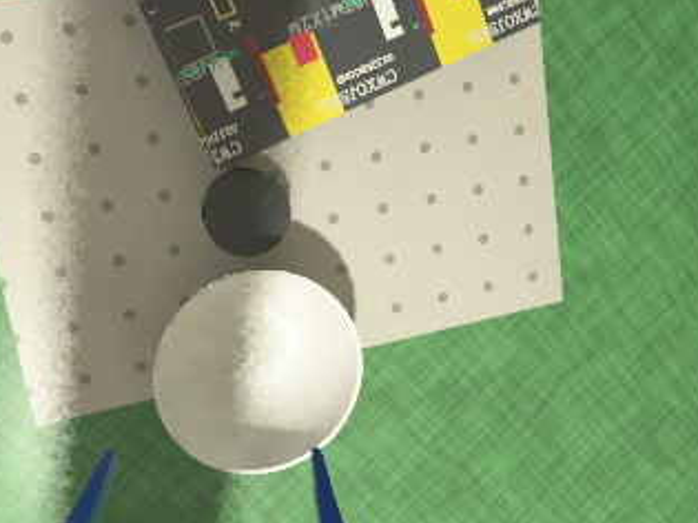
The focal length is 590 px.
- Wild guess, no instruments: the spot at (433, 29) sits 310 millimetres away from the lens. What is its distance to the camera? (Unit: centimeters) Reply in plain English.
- That's 37.7 centimeters.
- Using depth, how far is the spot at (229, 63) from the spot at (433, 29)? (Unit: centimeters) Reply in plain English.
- Estimated: 13.4 centimeters.
